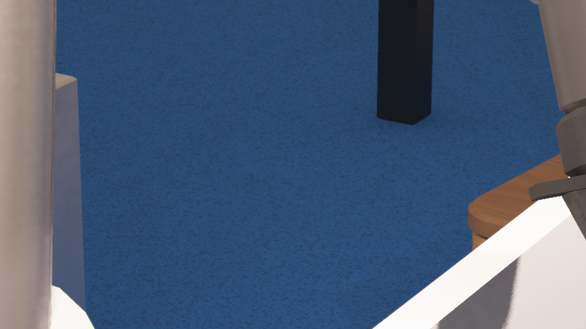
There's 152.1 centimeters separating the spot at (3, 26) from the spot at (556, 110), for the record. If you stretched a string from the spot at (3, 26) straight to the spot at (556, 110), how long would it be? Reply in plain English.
It's 152.1 centimeters, as stated.
